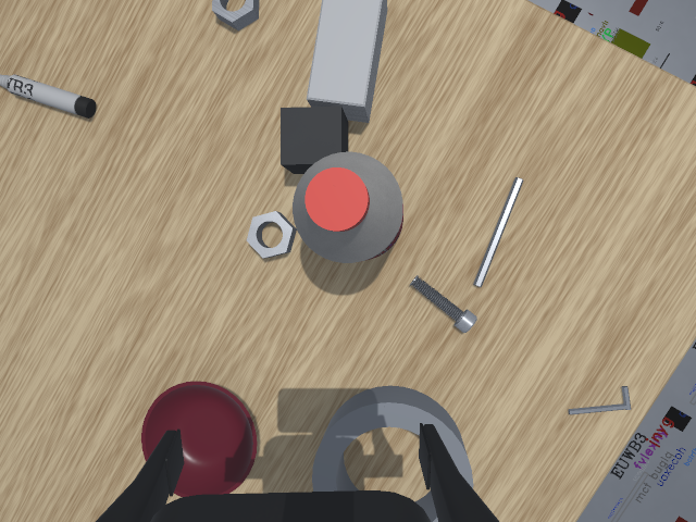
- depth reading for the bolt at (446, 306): 16.2 inches
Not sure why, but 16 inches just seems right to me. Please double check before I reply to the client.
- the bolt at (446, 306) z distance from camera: 16.2 inches
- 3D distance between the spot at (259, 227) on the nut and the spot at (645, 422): 44.1 inches
